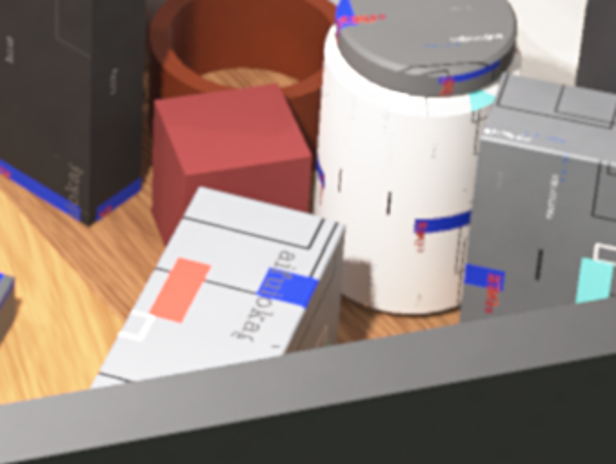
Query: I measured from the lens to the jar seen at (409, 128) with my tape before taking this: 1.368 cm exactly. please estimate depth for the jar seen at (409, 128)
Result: Roughly 1.368 meters. The 1.368 cm figure must have the wrong number or unit.
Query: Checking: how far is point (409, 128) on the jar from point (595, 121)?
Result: around 0.128 meters
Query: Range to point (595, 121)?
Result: around 1.26 meters
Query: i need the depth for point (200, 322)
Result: around 1.324 meters
